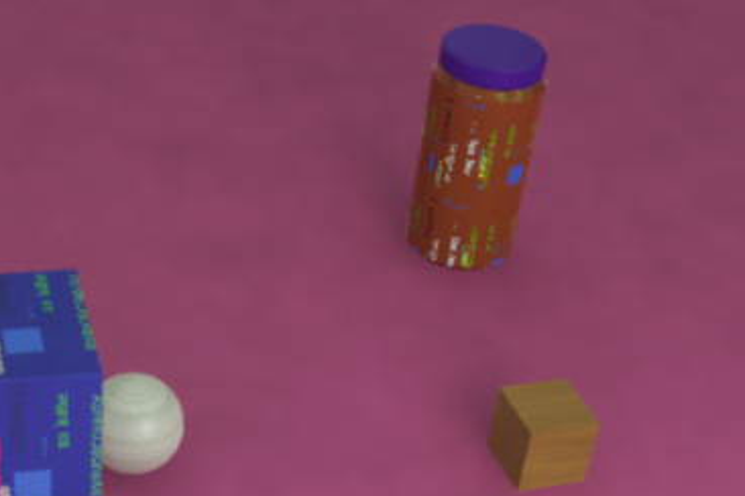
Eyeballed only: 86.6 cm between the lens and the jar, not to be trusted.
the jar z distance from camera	94.4 cm
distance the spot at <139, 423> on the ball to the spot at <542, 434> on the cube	21.5 cm
